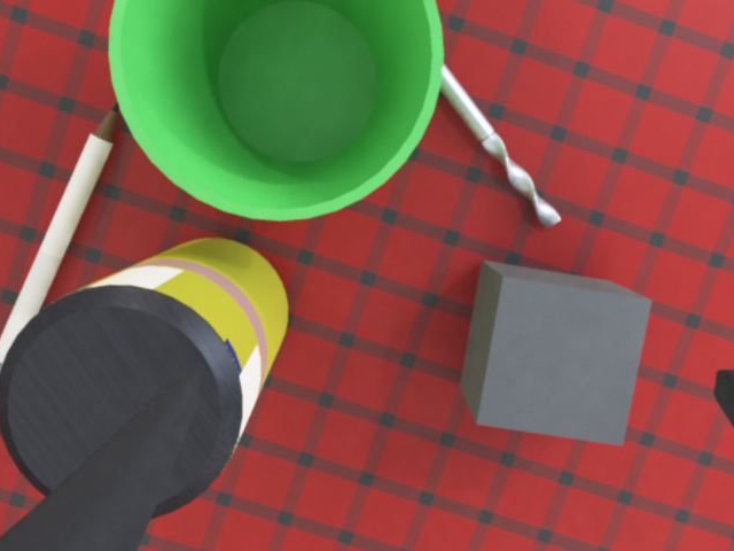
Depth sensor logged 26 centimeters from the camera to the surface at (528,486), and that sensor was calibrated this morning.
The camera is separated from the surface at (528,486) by 26 centimeters.
